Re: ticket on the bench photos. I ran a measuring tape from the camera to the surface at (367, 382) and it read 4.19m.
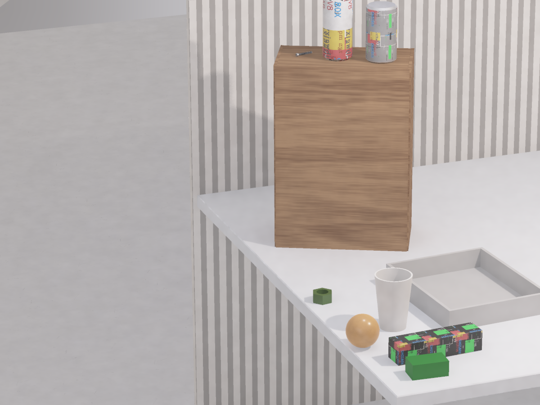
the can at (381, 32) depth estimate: 3.57m
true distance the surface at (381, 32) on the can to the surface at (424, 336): 0.57m
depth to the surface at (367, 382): 4.19m
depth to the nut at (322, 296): 3.46m
